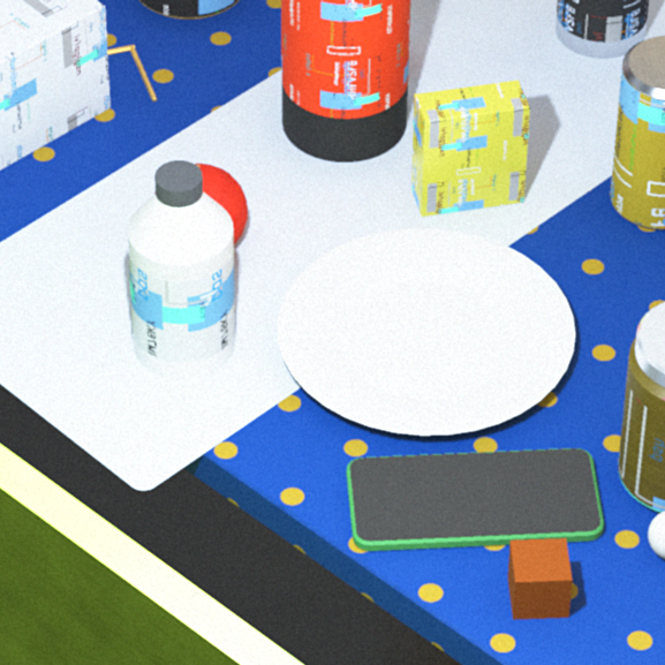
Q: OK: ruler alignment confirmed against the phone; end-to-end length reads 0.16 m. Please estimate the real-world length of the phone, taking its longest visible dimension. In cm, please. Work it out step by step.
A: Real span = 16.0 cm (from the question)
There's nothing to calculate: the length is 16.0 cm.
